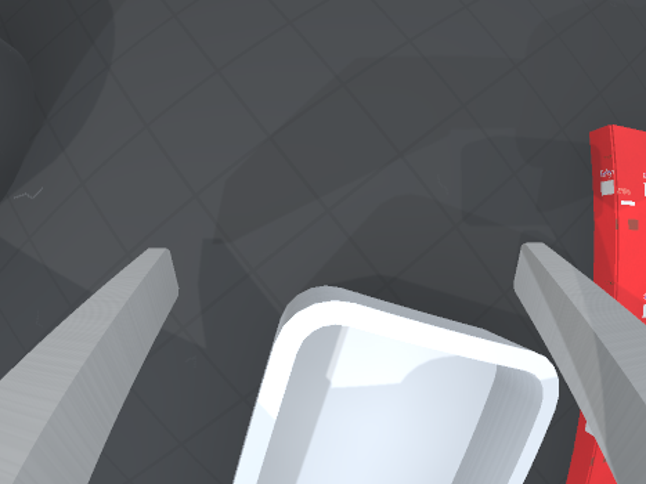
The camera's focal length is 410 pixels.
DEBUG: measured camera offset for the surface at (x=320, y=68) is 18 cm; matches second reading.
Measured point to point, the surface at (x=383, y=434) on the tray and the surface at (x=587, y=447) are 12 cm apart.
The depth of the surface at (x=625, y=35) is 19 cm.
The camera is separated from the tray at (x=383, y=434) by 18 cm.
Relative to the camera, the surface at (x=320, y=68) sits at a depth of 18 cm.
